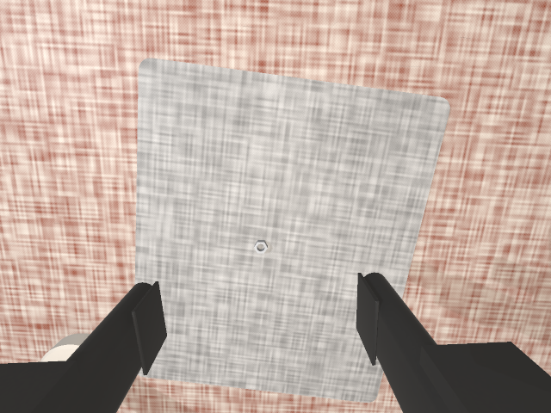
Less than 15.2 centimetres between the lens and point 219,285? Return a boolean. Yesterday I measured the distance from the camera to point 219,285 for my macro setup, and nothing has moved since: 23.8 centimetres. false
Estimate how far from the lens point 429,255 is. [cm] It's 23.2 centimetres away.
